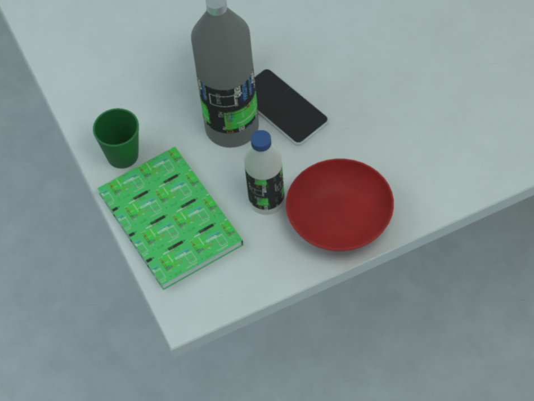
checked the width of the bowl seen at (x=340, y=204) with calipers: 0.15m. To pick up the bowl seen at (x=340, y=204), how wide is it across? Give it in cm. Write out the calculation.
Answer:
True size = 15.0 cm (given)
No estimate is needed, so the answer is 15.0 cm.
